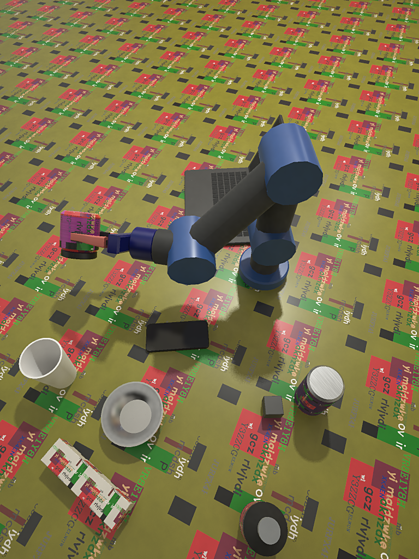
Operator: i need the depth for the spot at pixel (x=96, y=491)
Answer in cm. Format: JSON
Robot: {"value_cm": 58.1}
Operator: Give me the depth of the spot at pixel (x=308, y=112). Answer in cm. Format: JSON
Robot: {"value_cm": 125.5}
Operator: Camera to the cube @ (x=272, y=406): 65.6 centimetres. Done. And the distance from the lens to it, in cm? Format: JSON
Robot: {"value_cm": 65.6}
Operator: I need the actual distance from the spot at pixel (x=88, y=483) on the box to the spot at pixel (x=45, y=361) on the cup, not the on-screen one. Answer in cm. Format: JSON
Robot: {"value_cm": 25.6}
